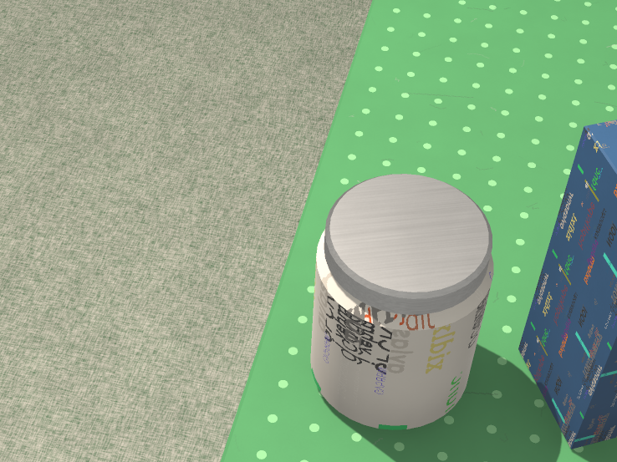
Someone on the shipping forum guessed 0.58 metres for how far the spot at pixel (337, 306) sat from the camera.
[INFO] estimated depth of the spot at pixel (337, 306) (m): 0.496
